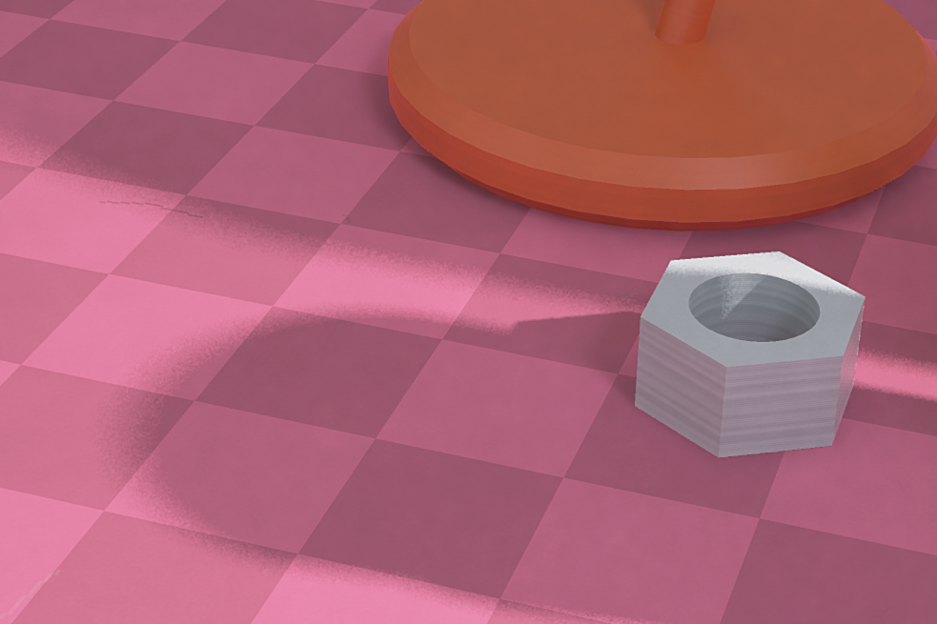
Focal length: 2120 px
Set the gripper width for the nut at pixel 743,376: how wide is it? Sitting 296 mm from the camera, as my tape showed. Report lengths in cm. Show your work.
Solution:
Depth = 29.6 cm (given)
Edges: (638, 341), (855, 368)
Size in the image = sqrt((855 - 638)**2 + (368 - 341)**2) = 219 px
Actual size = depth * size in the image / focal length = 29.6 * 219 / 2120 = 3.1 cm
